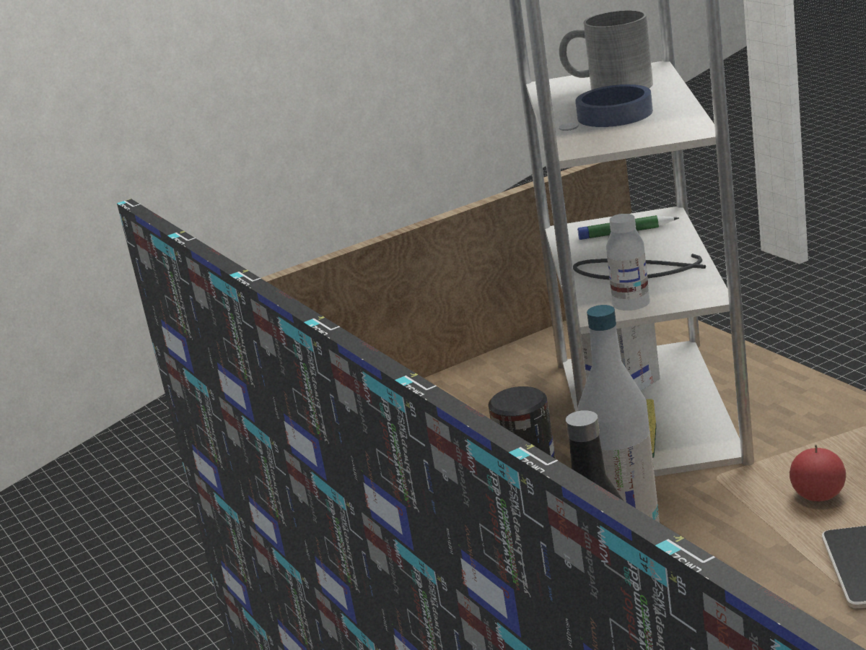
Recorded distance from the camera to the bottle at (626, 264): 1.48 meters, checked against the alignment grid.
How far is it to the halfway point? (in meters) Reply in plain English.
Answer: That would be 0.74 meters.
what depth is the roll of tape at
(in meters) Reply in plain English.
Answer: 1.48 meters.
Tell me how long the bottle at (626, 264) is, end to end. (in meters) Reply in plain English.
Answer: 0.1 meters.
